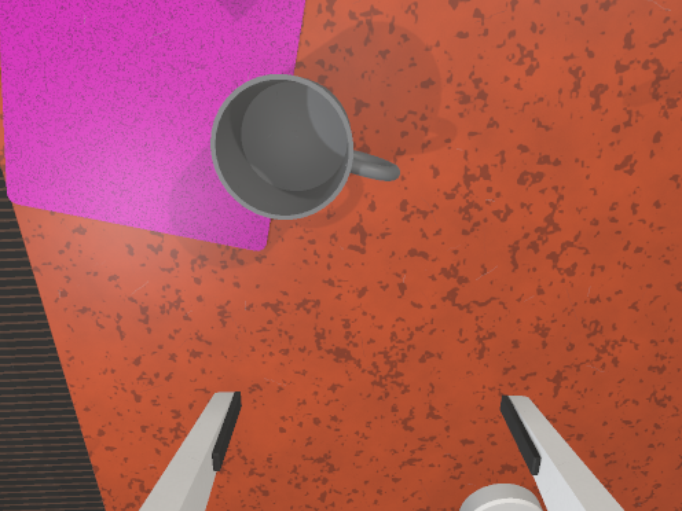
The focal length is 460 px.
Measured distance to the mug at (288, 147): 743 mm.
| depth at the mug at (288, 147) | 743 mm |
